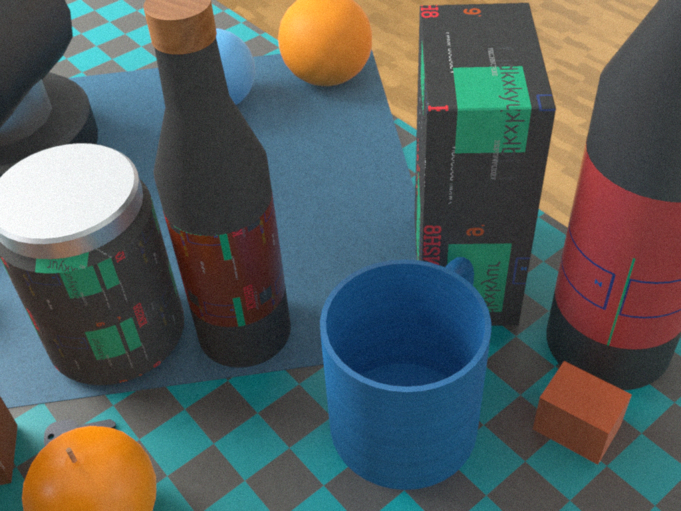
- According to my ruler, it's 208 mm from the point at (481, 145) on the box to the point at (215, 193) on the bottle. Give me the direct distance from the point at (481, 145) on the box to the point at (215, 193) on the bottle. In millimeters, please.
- 208 mm.
